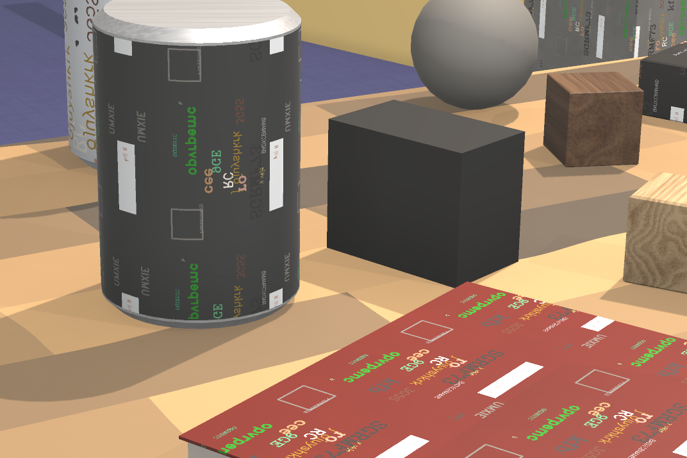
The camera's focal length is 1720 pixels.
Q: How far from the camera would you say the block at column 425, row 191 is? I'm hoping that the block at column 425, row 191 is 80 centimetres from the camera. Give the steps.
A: True size ≈ 7.8 cm
Endpoints: (328, 189), (521, 199)
Size in the image = sqrt((521 - 328)^2 + (199 - 189)^2) = 193 px
Depth = focal length * true size / size in the image = 1720 * 7.8 / 193 = 69.5 cm
